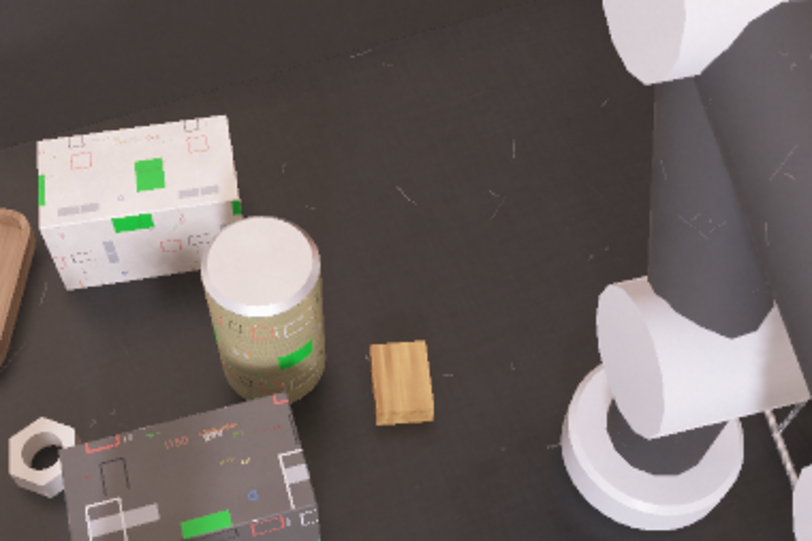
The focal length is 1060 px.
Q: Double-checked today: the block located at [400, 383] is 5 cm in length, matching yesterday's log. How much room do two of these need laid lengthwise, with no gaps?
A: That comes to 10 cm.
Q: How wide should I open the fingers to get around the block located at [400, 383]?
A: 3.4 cm
